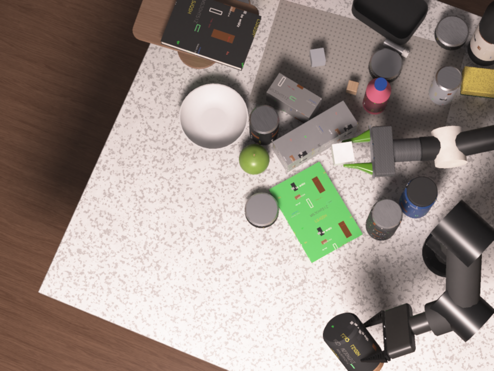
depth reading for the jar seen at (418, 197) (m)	2.65
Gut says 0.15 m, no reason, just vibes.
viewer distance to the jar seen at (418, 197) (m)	2.65
